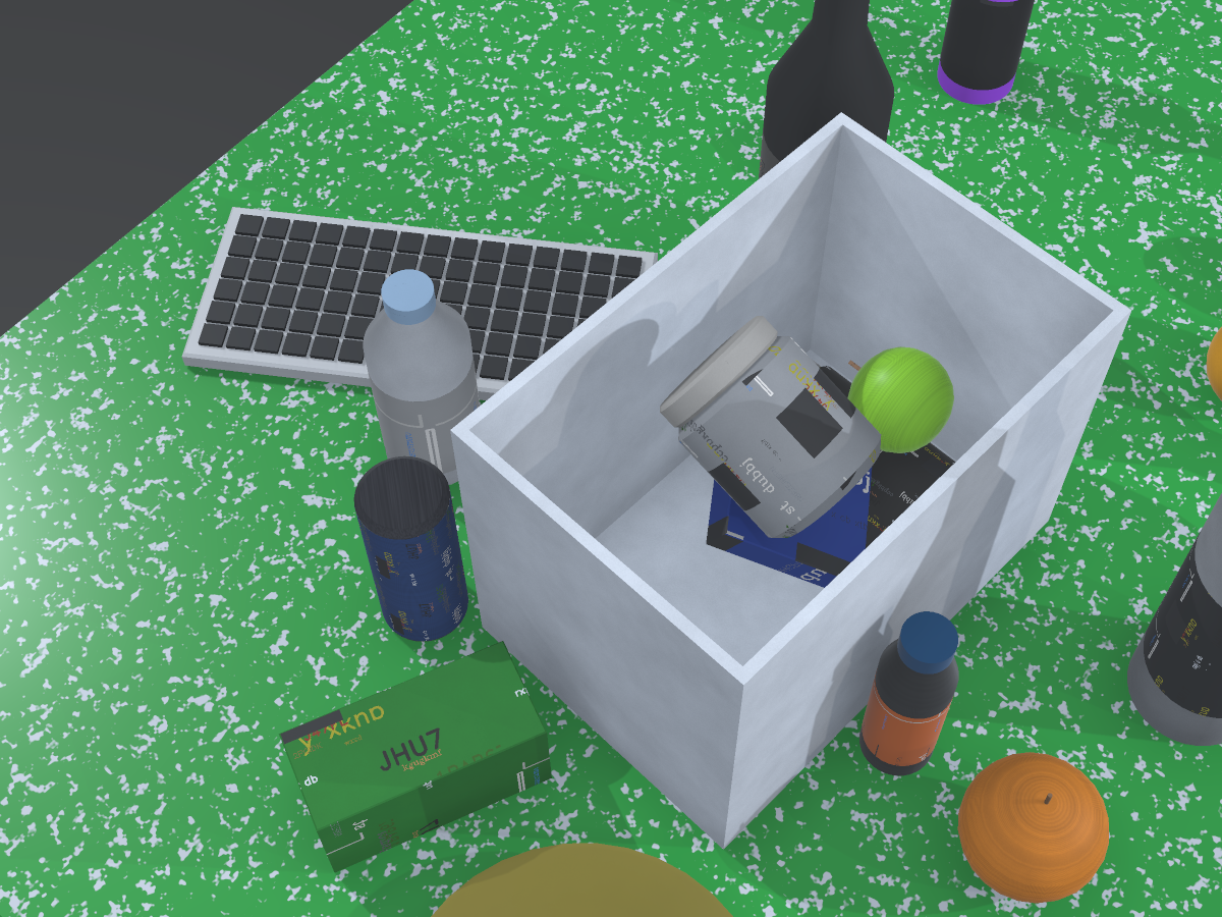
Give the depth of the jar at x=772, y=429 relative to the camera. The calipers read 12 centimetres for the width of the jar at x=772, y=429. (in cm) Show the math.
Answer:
Actual size = 12.0 cm, as given
Endpoints: (706, 358), (839, 500)
Size in pixels = √((839 - 706)² + (500 - 358)²) = 195 px
Focal length ≈ 1760 px
Distance from the camera = focal length · actual size / size in pixels = 1760 · 12.0 / 195 = 108.3 cm
